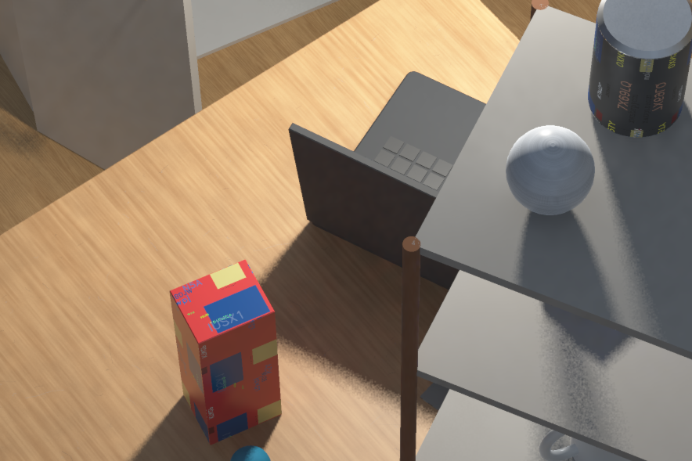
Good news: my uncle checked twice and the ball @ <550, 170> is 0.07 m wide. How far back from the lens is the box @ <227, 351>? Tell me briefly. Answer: 2.56 m.
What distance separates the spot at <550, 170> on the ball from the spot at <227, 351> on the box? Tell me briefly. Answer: 0.59 m
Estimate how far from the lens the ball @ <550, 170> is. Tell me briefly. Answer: The depth is 2.07 m.
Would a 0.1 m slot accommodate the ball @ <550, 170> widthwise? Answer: yes
